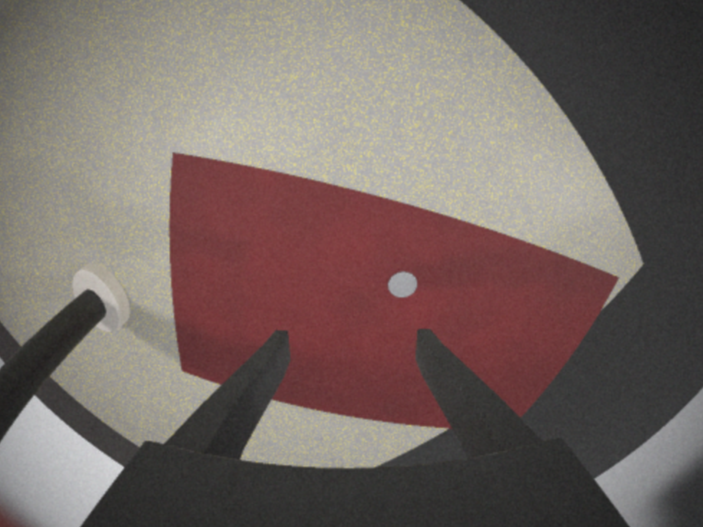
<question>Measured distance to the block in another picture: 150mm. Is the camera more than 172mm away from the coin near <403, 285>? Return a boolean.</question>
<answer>true</answer>
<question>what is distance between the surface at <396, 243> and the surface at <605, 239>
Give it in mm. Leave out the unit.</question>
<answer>227</answer>
